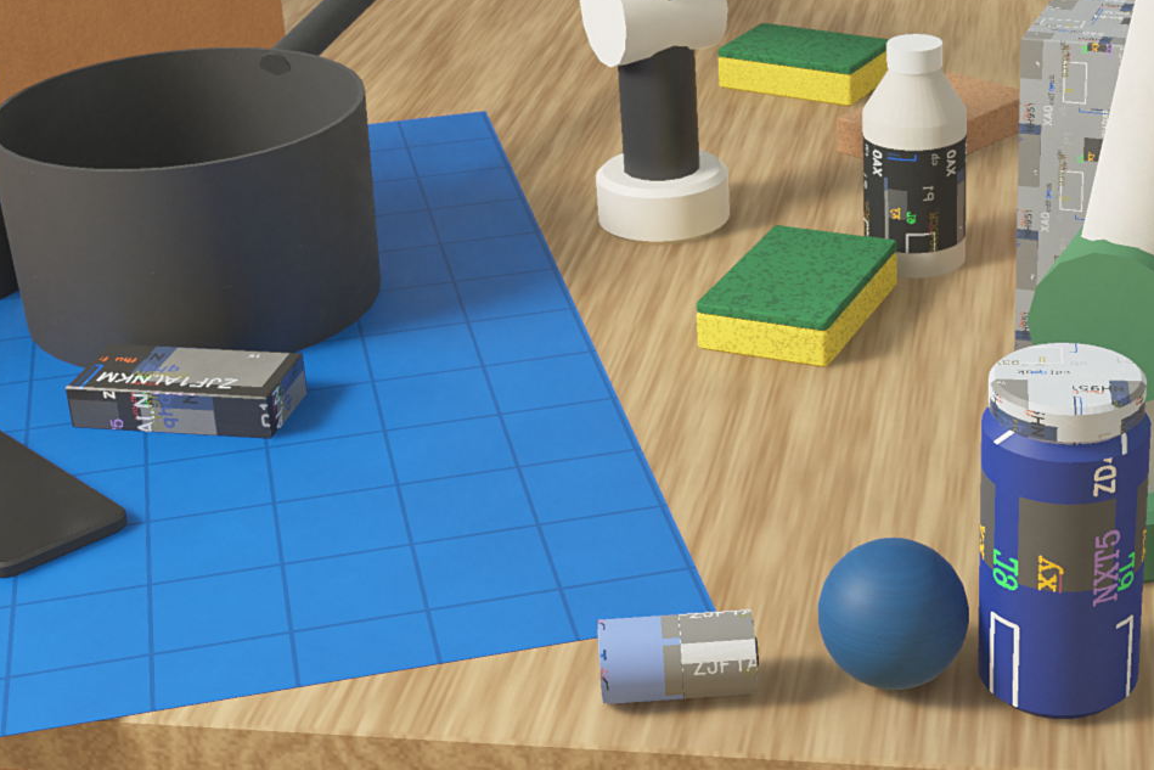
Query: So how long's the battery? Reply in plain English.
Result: 0.061 metres.
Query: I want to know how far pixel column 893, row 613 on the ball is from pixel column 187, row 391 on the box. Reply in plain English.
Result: I'd say 0.418 metres.
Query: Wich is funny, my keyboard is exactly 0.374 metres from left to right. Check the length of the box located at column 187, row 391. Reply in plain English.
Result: Probably 0.114 metres.
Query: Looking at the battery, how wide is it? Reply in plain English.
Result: 0.032 metres
